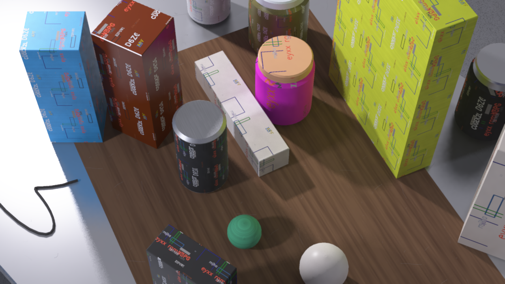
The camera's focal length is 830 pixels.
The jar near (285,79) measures 77 mm across.
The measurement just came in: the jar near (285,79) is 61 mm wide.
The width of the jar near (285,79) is 61 mm.
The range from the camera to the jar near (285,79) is 848 mm.
